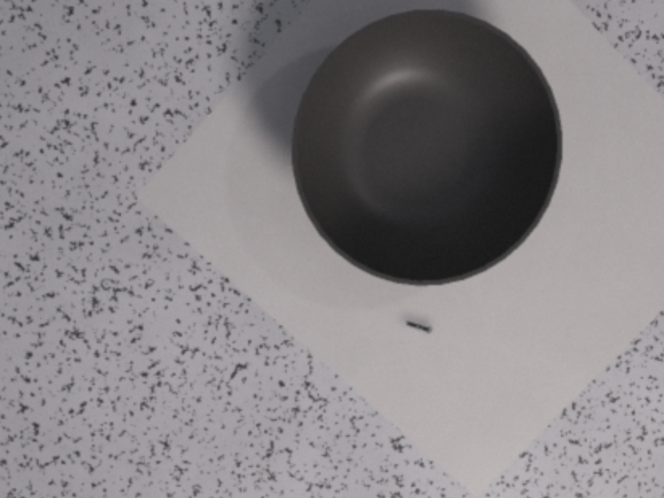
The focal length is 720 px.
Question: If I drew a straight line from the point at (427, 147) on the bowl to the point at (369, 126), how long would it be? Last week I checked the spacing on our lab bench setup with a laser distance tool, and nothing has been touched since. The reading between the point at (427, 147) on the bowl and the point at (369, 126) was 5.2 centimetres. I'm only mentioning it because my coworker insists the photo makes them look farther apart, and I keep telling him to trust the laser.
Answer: No need to estimate: it's 5.2 centimetres.

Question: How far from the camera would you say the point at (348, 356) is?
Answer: 63 centimetres.

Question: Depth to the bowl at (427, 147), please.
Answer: The camera is 60.2 centimetres from the bowl at (427, 147).

